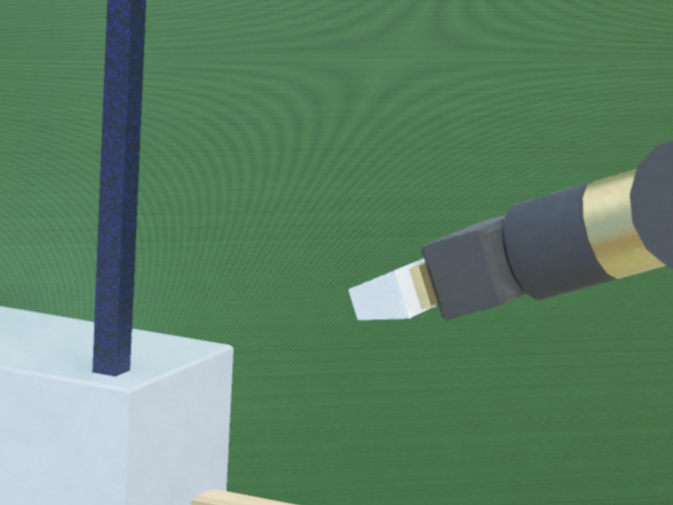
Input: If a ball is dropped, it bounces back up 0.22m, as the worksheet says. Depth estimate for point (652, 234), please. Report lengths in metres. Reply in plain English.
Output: The camera sees point (652, 234) at a depth of 1.68m.
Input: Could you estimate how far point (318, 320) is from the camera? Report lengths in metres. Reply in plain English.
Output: The camera sees point (318, 320) at a depth of 4.72m.
